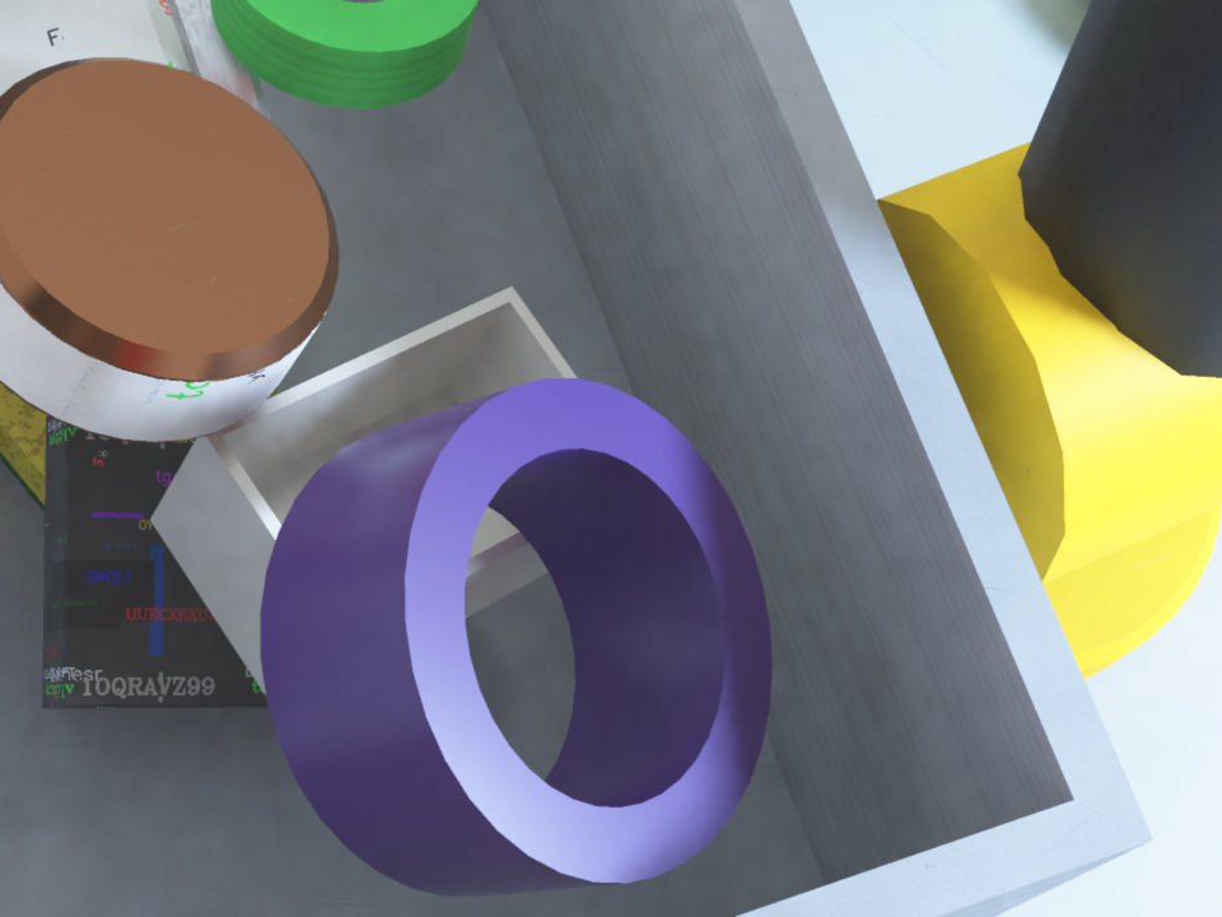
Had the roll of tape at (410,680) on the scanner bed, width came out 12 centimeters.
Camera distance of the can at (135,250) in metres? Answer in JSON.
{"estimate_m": 0.518}
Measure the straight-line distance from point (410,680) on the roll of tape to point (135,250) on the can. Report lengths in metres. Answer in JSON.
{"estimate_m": 0.118}
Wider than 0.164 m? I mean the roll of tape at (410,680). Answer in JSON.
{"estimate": false}
